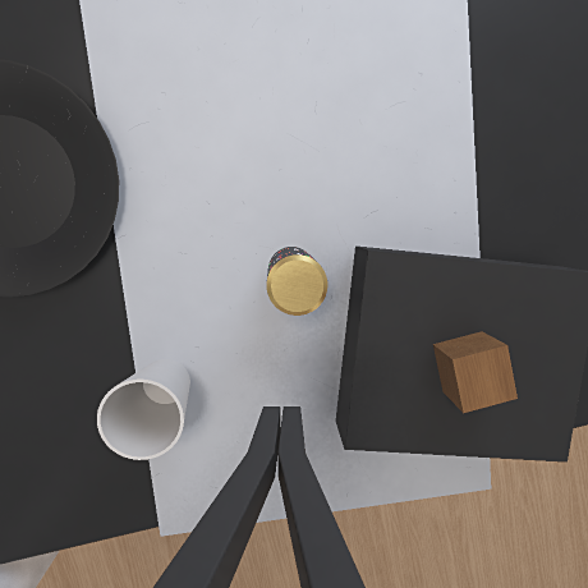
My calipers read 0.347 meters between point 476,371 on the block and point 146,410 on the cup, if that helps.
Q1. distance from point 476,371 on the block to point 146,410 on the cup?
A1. 0.347 meters

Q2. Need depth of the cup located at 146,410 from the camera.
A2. 0.52 meters

